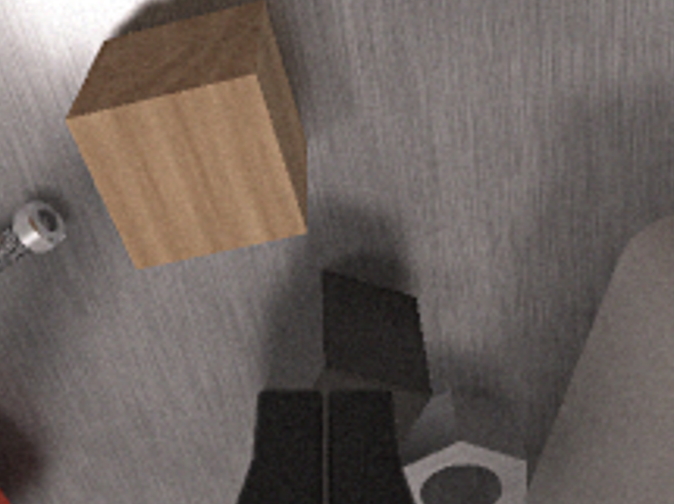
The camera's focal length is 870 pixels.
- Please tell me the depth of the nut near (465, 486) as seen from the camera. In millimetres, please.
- 280 millimeters.
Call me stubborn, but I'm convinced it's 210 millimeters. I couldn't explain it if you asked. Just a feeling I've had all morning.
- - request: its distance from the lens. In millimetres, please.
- 280 millimeters.
